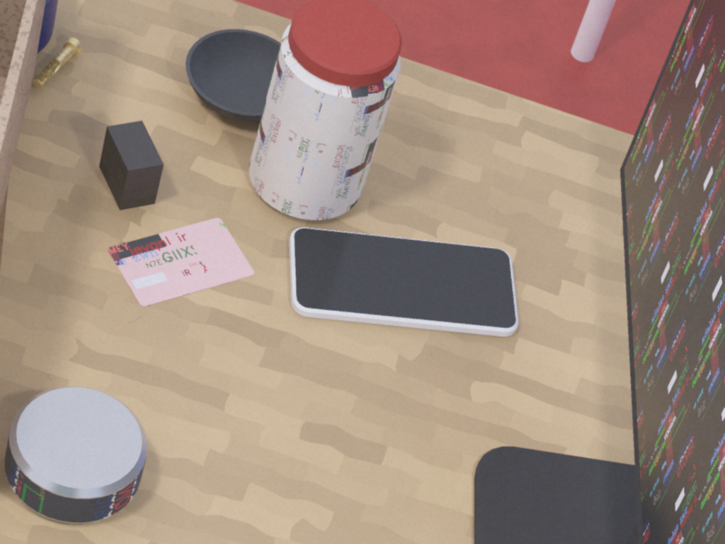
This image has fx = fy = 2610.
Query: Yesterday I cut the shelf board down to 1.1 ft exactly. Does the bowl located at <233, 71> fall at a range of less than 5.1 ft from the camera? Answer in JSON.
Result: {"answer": false}
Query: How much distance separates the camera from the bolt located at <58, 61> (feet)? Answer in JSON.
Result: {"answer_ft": 6}
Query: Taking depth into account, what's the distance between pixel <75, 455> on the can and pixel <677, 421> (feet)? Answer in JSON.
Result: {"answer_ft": 1.2}
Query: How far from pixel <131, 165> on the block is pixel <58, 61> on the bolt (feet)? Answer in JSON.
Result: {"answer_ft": 0.4}
